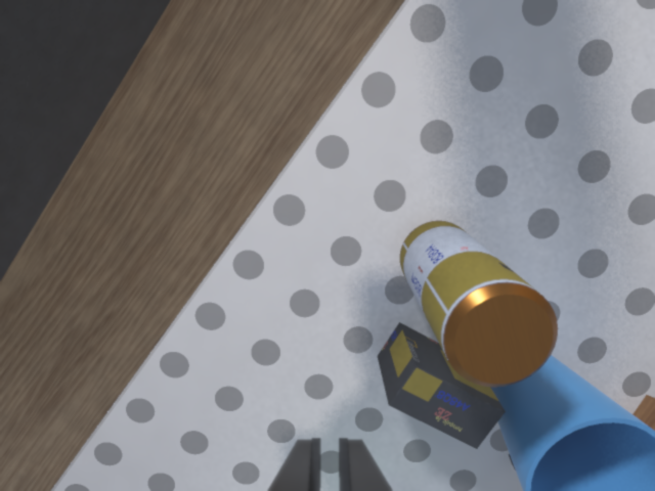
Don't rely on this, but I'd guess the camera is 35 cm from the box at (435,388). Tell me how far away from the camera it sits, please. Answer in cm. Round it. Approx. 30 cm
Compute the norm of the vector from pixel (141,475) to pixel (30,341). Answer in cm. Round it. Approx. 83 cm
